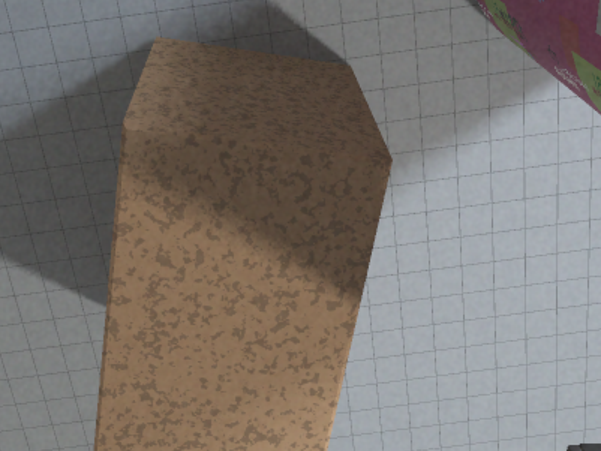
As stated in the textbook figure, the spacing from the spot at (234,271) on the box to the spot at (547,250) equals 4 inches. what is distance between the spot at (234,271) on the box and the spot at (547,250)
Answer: 4 inches
